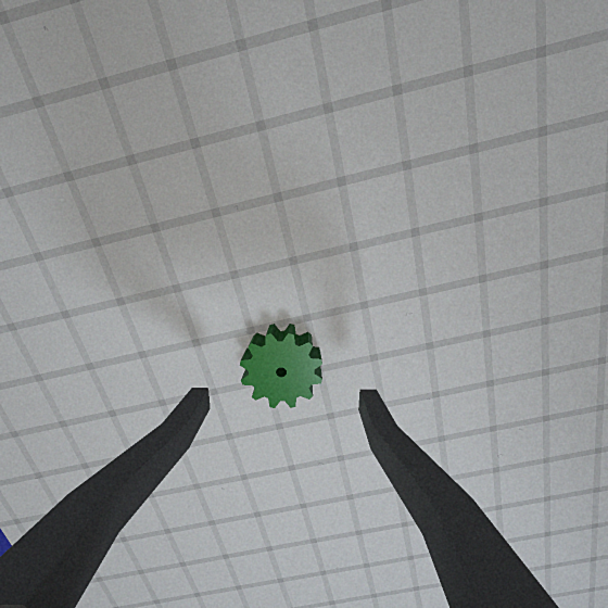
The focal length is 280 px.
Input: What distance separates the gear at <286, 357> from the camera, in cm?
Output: 17
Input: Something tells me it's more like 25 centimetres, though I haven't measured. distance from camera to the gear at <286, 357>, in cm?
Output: 17
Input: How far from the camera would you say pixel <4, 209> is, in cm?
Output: 16.5
